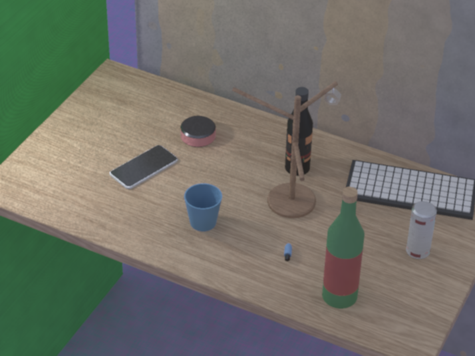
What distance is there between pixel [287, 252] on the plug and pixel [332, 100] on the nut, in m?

0.35 m

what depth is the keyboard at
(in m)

2.97 m

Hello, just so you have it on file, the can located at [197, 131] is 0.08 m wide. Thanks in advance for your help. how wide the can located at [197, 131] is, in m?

0.08 m

